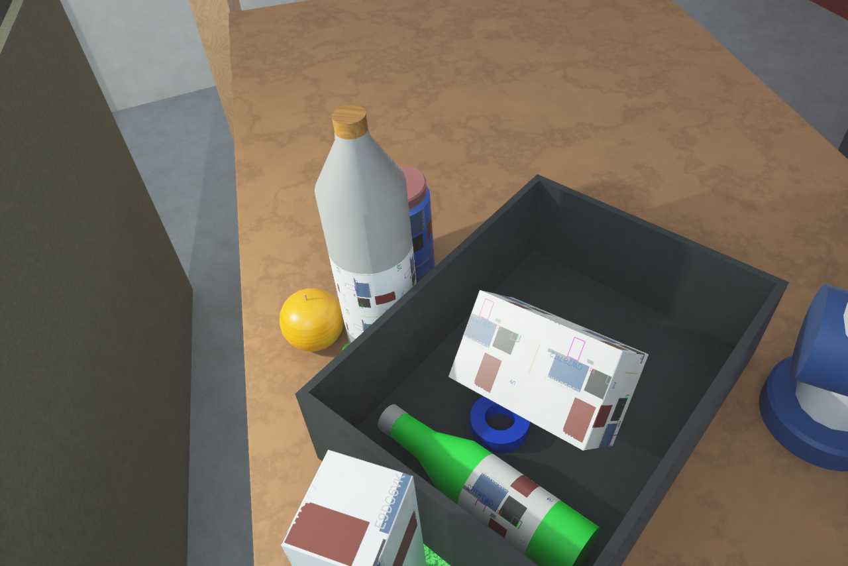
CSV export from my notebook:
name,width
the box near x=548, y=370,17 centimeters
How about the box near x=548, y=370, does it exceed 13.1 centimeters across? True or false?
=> True.
